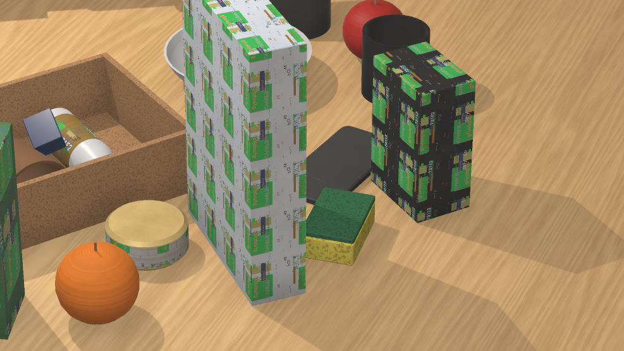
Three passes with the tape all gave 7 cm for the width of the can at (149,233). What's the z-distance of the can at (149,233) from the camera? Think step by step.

Actual span = 7.0 cm (your figure)
Opposite edges: (105, 236), (188, 233)
Span in pixels = sqrt((188 - 105)**2 + (236 - 233)**2) = 83 px
Focal length ~ 2150 px
Distance = focal length * actual span / span in pixels = 2150 * 7.0 / 83 = 181.3 cm
